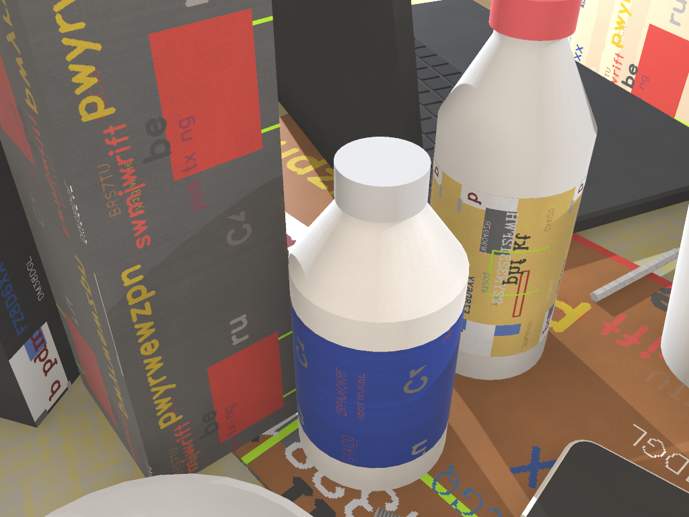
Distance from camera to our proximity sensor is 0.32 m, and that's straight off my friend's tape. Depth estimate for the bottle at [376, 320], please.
0.219 m
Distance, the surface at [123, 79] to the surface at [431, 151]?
0.298 m
